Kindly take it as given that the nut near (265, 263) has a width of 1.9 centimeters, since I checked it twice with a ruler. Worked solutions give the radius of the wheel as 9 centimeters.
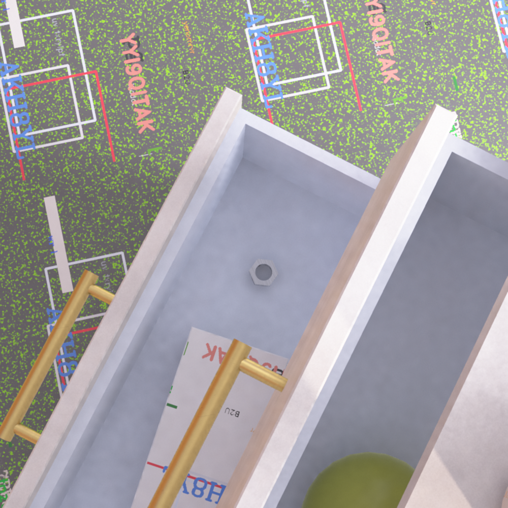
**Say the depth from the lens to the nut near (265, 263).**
about 72.2 centimeters

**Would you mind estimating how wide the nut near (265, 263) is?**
1.9 centimeters

